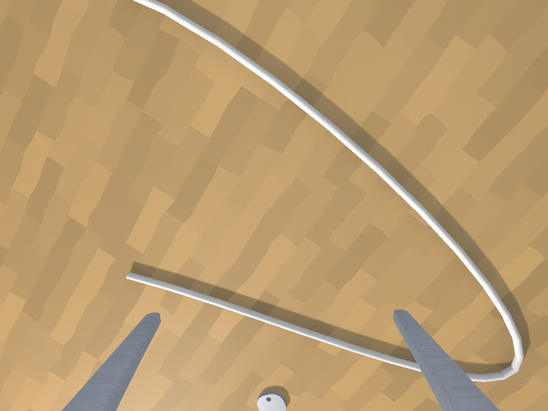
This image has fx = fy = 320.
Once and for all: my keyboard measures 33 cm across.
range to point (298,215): 21 cm
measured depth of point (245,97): 20 cm
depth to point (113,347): 26 cm
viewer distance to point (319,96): 19 cm
